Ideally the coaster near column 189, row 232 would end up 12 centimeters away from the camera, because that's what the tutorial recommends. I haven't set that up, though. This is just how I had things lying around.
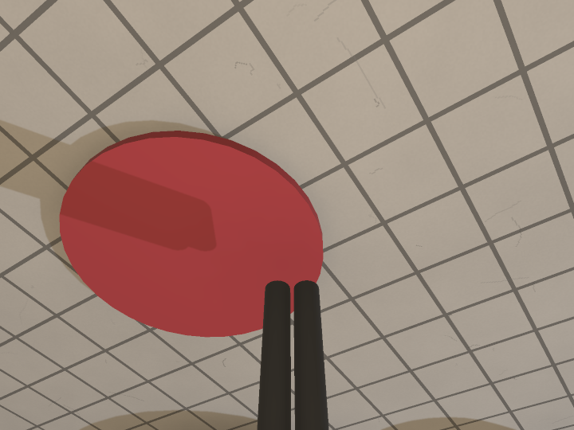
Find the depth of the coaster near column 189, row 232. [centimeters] 15
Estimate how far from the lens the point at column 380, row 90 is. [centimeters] 13
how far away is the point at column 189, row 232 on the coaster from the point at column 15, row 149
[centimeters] 6
